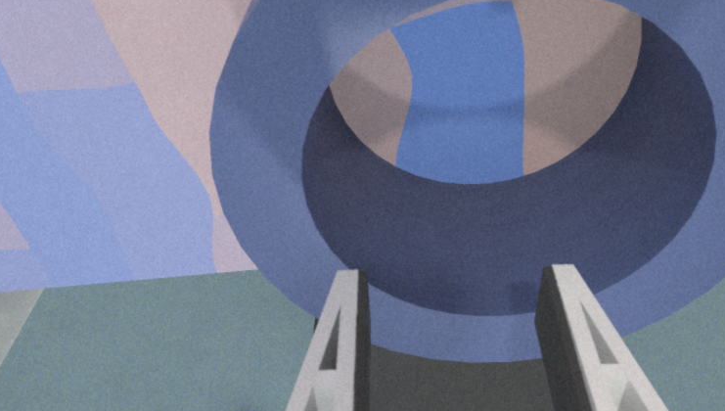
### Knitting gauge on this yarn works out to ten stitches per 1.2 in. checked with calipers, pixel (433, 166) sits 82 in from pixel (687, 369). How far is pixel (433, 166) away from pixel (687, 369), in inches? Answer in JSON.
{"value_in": 82}

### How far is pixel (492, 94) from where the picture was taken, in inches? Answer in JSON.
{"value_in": 7.8}

